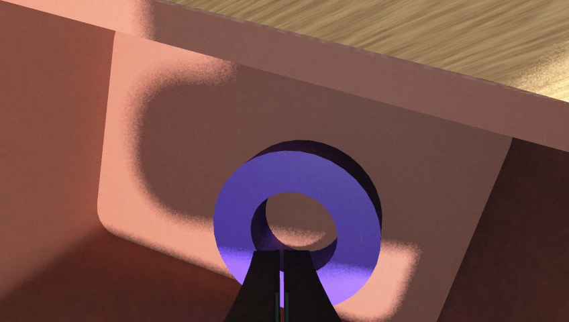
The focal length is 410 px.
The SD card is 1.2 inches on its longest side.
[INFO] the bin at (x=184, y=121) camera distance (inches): 6.6
